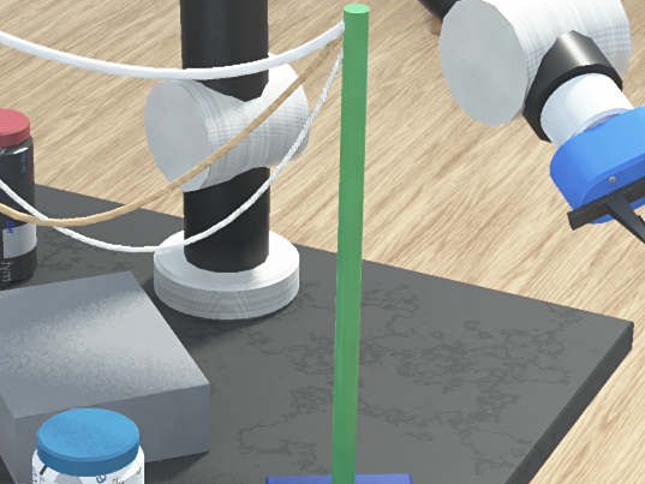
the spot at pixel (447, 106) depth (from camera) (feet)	15.7
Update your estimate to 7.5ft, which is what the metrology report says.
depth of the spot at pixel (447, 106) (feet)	7.5
